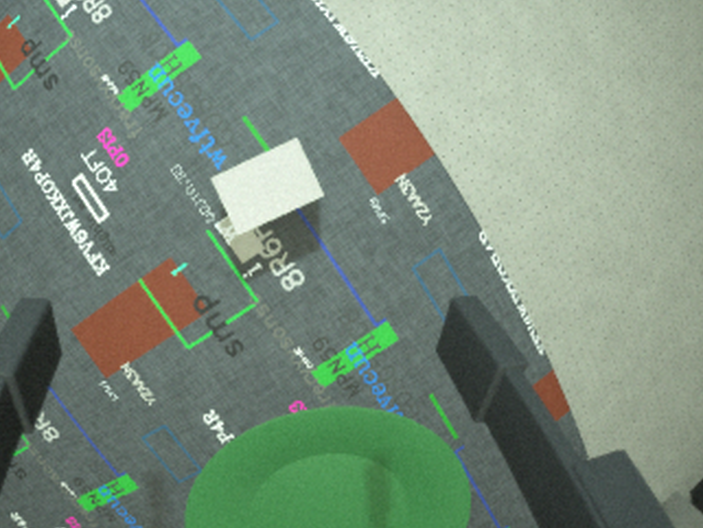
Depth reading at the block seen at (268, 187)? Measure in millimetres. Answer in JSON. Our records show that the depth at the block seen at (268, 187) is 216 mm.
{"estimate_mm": 216}
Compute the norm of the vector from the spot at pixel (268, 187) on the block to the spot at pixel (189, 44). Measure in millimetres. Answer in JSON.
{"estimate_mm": 105}
